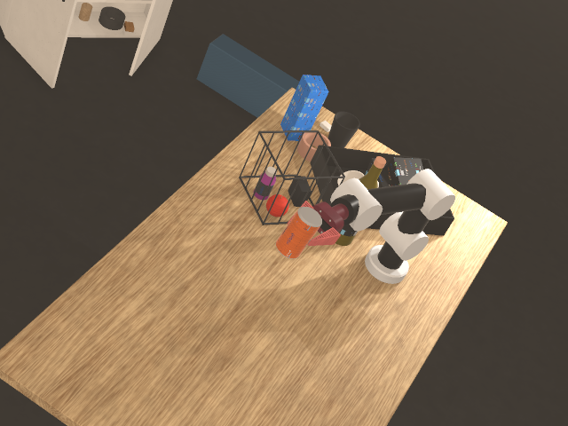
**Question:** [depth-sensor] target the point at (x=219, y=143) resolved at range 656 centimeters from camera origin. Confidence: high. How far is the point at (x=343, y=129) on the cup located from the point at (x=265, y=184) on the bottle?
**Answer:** 54 centimeters

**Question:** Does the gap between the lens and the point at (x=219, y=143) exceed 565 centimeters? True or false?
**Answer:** True

